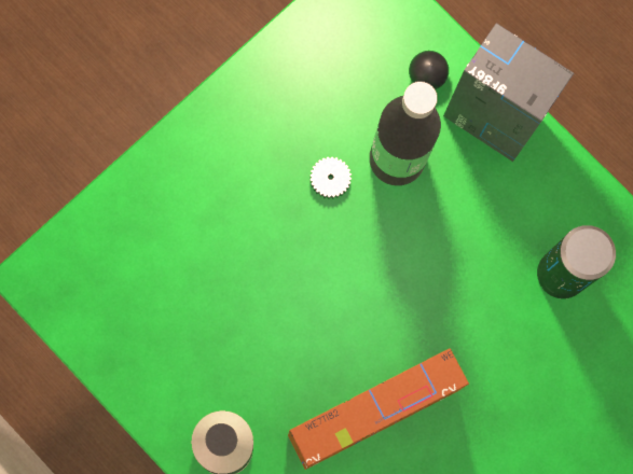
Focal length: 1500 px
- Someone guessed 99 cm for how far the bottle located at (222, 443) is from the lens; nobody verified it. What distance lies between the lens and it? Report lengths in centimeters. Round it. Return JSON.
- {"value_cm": 139}
